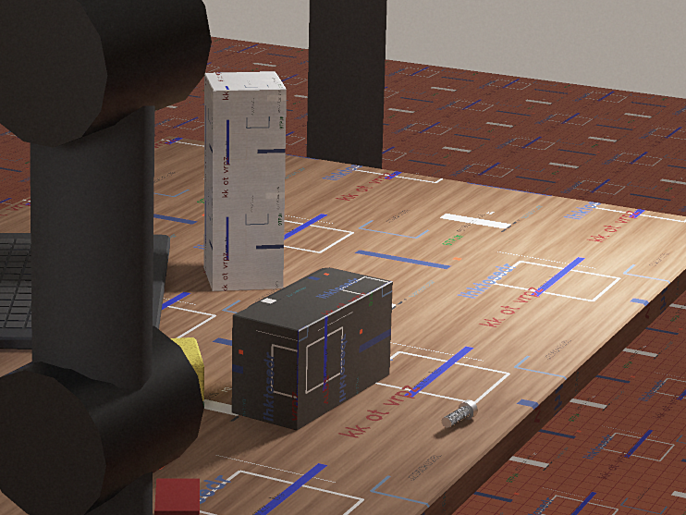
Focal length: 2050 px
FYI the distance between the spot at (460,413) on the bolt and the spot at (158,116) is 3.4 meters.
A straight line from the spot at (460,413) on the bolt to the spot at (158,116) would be 3.4 meters long.
